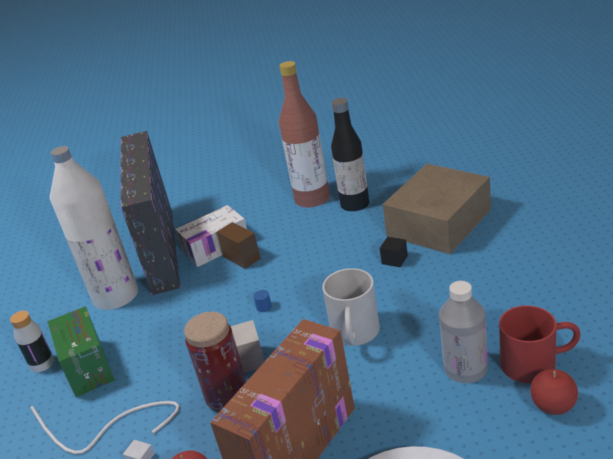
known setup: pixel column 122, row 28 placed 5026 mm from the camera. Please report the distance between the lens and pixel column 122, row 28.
5026 mm

